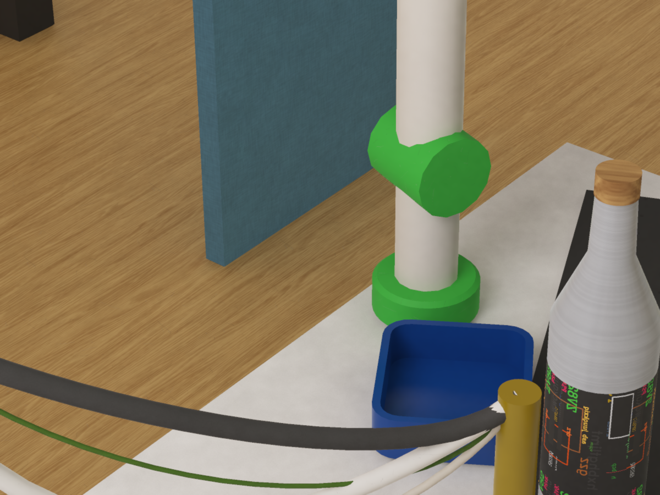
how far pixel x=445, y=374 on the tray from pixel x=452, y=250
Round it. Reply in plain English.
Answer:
Somewhere around 0.1 m.
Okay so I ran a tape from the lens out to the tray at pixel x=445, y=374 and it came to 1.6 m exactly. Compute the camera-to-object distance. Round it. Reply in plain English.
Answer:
I'll go with the given 1.6 m.
